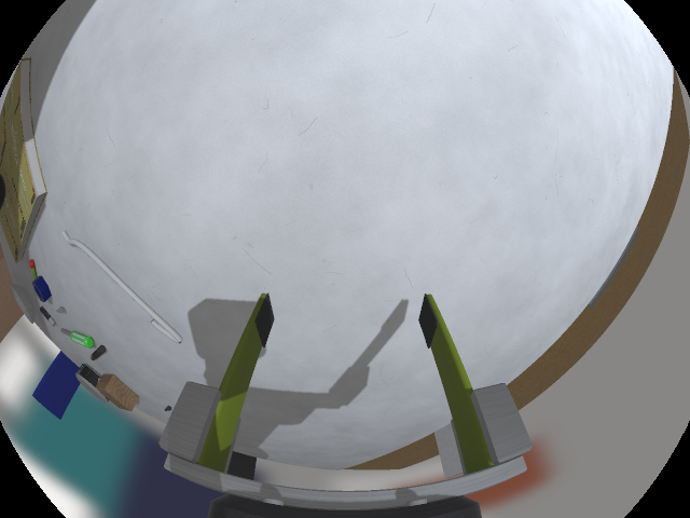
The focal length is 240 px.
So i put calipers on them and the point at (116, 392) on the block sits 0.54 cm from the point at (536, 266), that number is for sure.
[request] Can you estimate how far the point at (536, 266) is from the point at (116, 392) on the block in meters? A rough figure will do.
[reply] About 0.54 meters, going by the photo. Is 0.54 cm a typo?
